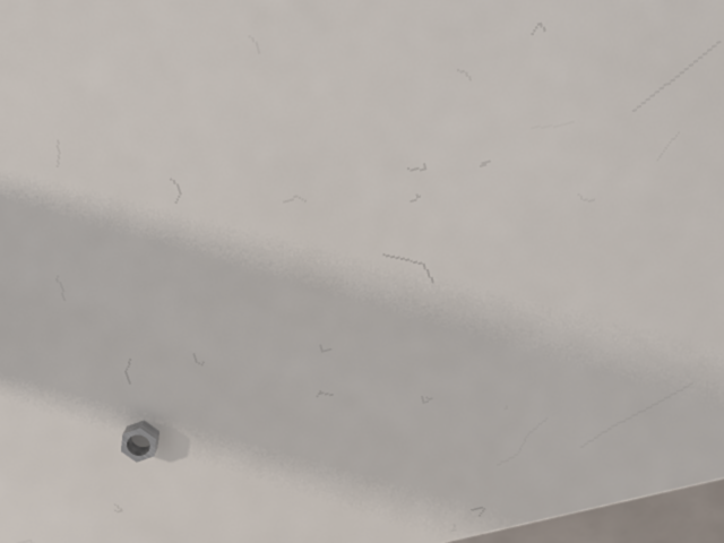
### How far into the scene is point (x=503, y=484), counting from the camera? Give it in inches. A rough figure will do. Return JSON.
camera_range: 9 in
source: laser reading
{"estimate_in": 9}

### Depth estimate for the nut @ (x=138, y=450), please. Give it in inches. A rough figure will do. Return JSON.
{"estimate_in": 8}

